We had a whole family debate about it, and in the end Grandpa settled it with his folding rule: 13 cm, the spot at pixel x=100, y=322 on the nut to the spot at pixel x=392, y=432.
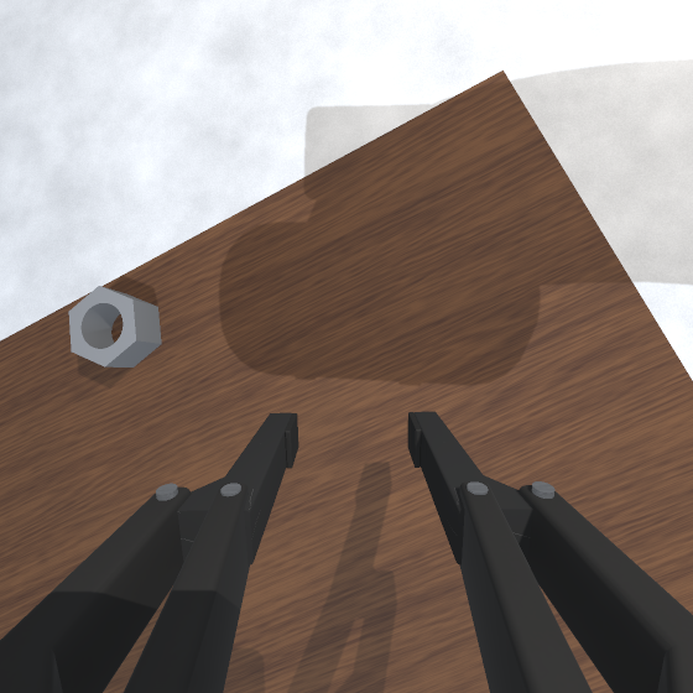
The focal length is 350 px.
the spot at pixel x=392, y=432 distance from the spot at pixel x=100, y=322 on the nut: 13 cm
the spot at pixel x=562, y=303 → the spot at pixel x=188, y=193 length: 16 cm
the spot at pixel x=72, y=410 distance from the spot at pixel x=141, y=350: 5 cm
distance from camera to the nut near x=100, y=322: 15 cm
